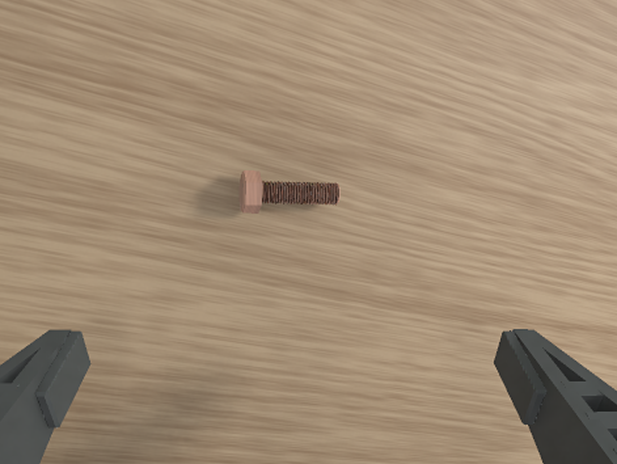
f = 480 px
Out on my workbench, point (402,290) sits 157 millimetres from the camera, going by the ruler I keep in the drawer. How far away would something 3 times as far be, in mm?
471

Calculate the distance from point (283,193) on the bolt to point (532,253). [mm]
93

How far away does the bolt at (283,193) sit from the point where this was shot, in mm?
133

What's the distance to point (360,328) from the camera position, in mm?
156

